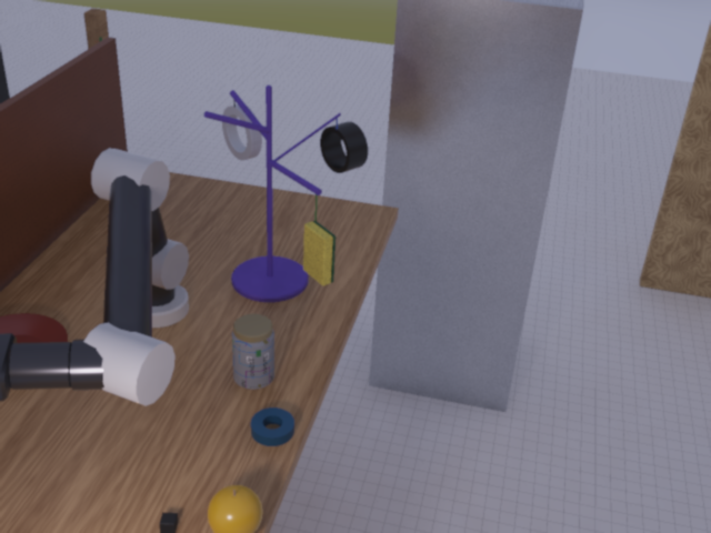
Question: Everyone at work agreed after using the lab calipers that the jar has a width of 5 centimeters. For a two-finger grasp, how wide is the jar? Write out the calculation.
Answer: Real size = 5.0 cm (from the question)
Answer: 5.0 cm
